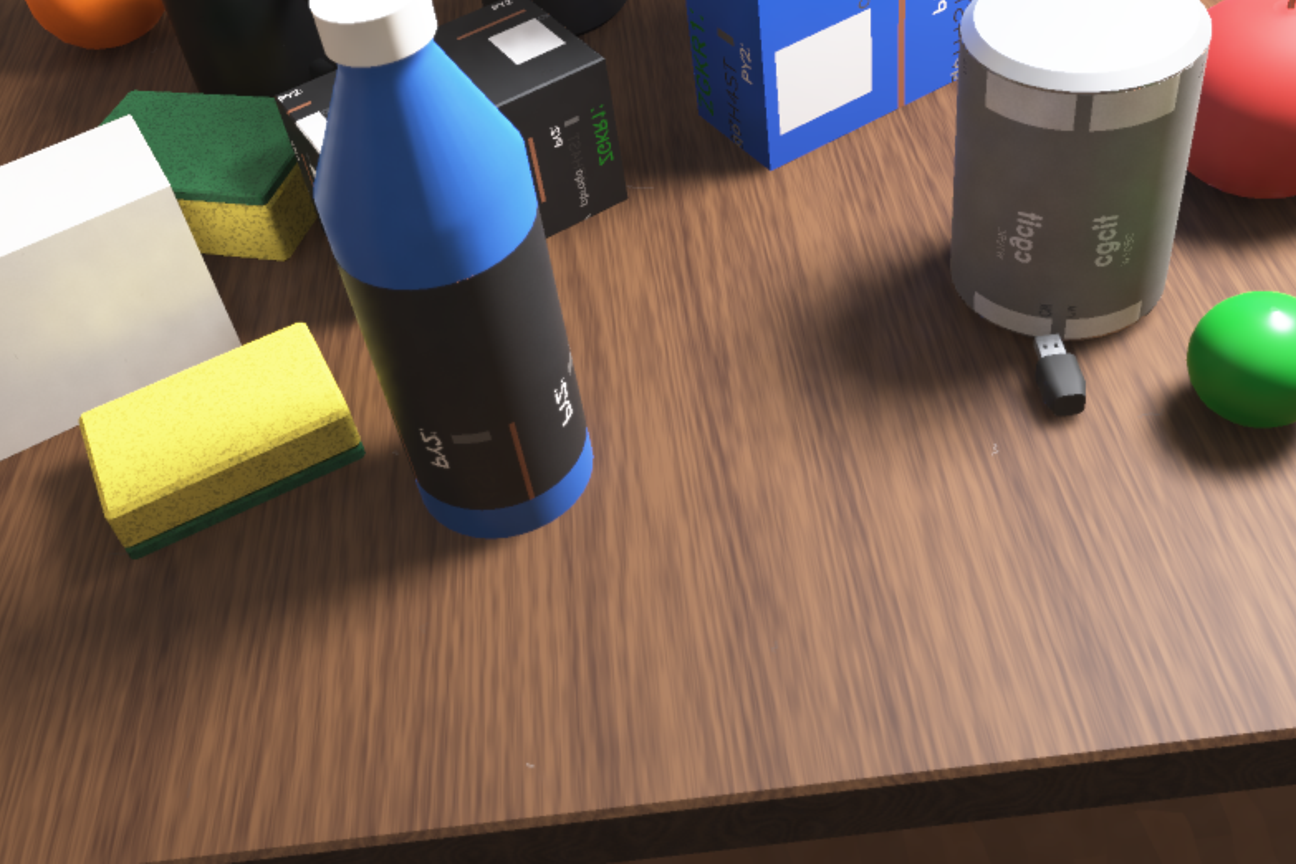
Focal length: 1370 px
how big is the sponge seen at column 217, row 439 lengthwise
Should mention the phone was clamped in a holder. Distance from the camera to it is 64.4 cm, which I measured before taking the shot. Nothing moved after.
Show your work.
Depth ≈ 64.4 cm (your figure)
Endpoints: (98, 491), (335, 385)
Size in pixels = sqrt((335 - 98)^2 + (491 - 385)^2) = 260 px
Actual size = depth * size in pixels / focal length = 64.4 * 260 / 1370 = 12.2 cm
